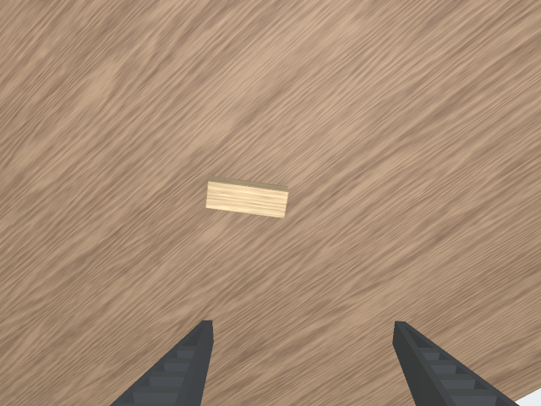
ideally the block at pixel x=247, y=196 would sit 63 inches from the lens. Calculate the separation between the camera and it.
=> roughly 16.4 inches
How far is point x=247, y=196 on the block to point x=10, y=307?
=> roughly 14.7 inches
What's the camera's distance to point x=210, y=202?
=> roughly 16.5 inches
